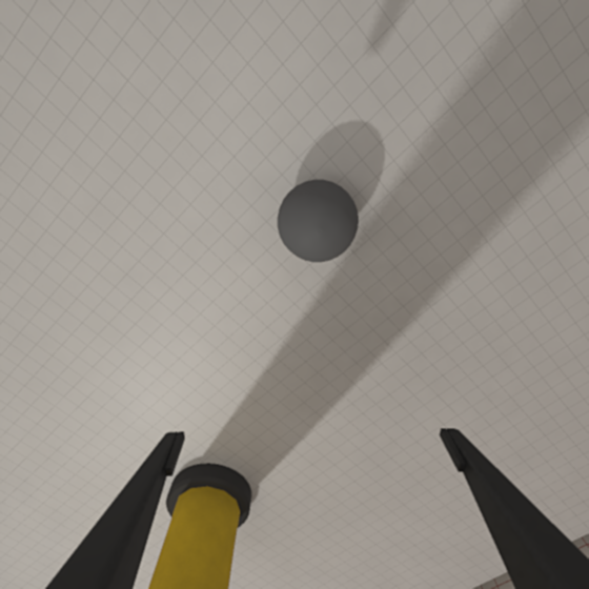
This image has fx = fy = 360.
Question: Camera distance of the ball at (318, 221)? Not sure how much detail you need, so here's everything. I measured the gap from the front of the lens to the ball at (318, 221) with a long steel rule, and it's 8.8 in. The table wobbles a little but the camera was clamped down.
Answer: 8.8 in

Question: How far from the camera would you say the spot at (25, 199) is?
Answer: around 10.8 in

